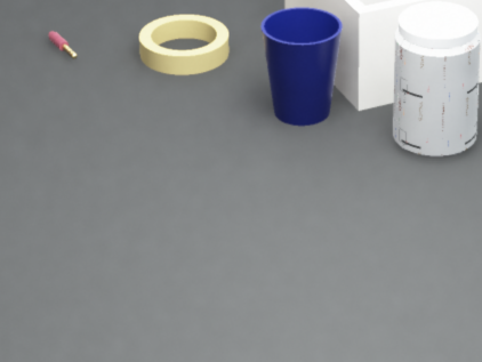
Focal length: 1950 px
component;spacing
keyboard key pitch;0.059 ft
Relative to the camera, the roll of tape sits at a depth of 7 ft.
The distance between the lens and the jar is 7 ft.
